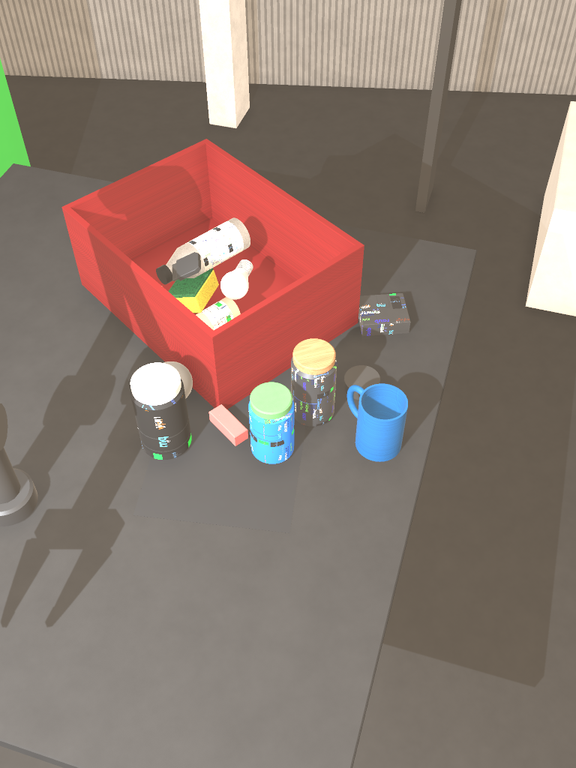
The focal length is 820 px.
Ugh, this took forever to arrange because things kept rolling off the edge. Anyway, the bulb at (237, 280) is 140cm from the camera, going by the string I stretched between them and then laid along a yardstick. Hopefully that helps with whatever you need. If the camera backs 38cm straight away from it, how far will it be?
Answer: 178cm
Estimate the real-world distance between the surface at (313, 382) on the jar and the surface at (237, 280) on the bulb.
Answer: roughly 28cm
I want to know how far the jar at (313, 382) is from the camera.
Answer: roughly 121.9cm
